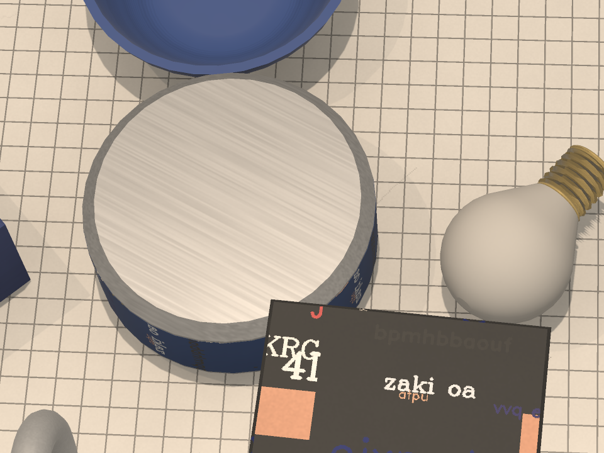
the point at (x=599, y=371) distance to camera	62 cm
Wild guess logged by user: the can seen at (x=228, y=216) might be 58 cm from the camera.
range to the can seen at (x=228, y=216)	61 cm
